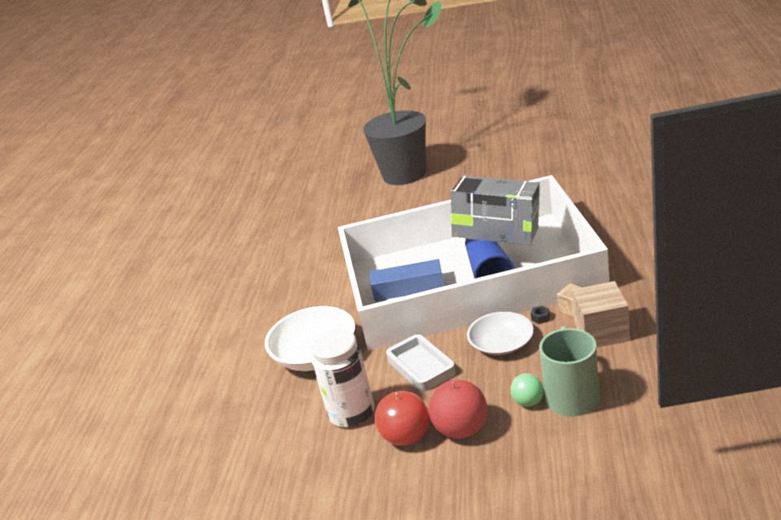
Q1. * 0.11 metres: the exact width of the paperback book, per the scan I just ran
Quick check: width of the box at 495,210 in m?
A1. About 0.14 metres

